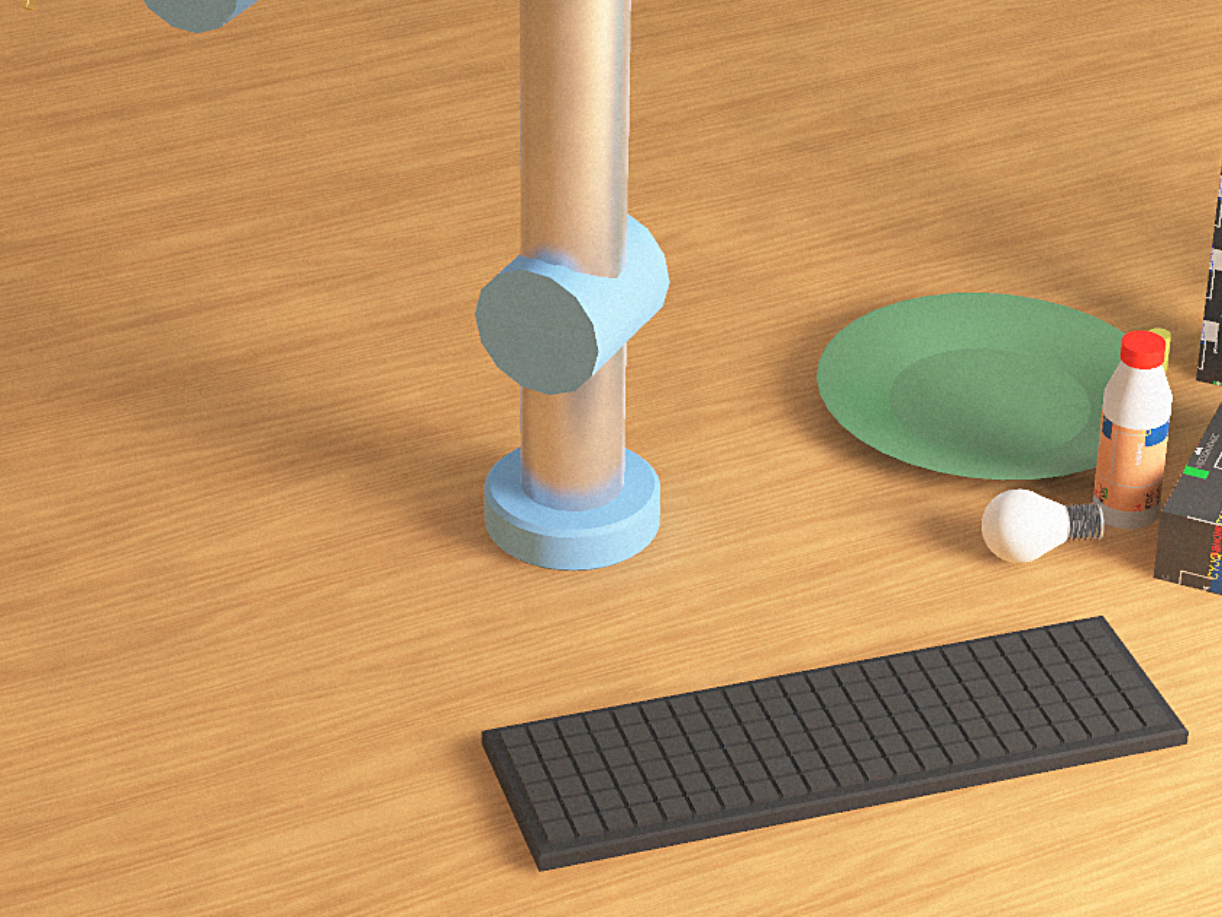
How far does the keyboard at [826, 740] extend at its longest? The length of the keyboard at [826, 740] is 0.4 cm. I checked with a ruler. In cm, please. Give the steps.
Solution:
0.4 cm can't be right, so I'll go by the picture.
Distance ≈ 214.5 cm
Edge pixels: (508, 801), (1148, 676)
Apparent size = √((1148 - 508)² + (801 - 676)²) = 652 px
Focal length ≈ 3360 px
Actual size = distance · apparent size / focal length = 214.5 · 652 / 3360 = 41.6 cm
